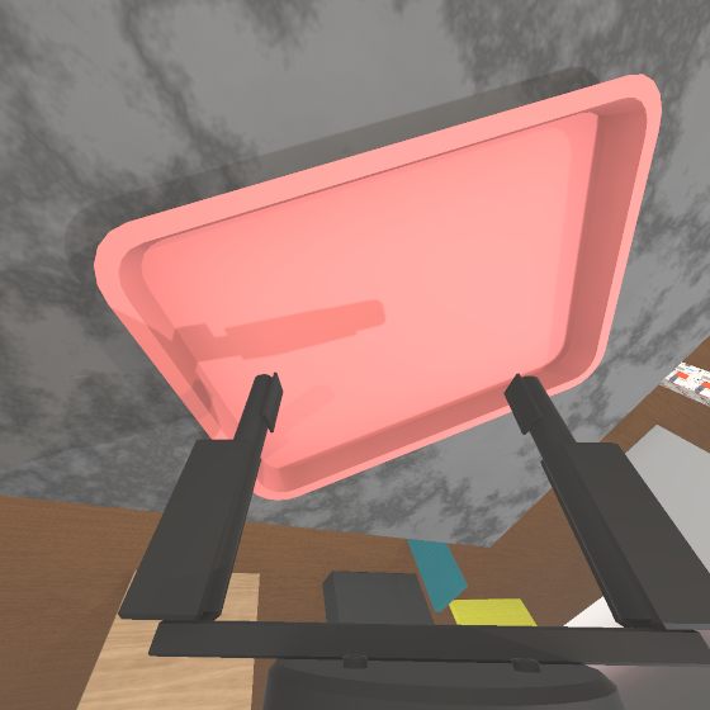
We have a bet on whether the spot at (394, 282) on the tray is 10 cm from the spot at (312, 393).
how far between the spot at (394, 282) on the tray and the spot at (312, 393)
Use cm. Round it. Just about 9 cm.
